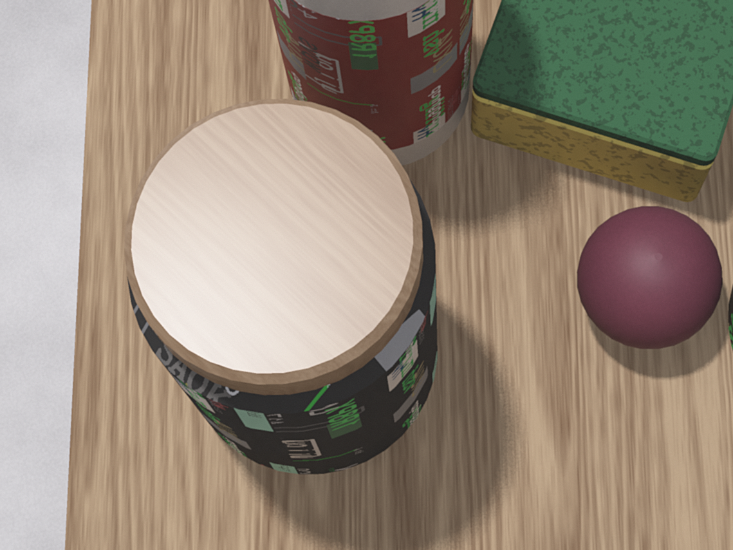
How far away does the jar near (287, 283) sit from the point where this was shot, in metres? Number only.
0.338
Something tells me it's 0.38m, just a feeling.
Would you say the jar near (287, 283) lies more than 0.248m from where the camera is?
Yes
